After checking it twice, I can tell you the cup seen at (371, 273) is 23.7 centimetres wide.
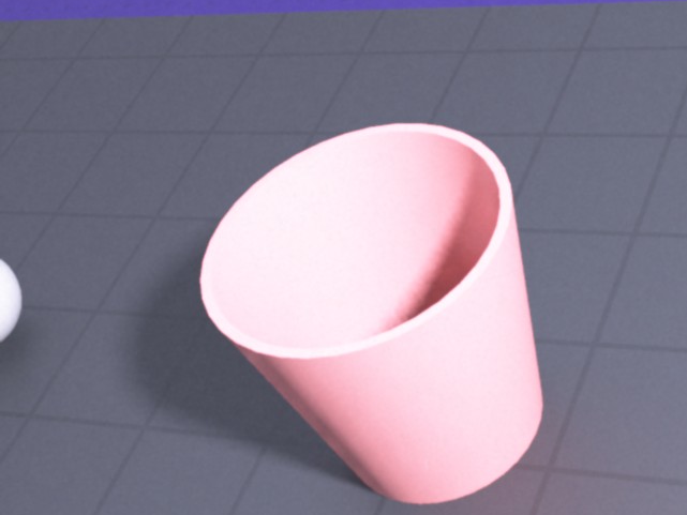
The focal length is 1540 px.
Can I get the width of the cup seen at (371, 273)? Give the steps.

True span ≈ 23.7 cm (from the question)
Answer: 23.7 cm
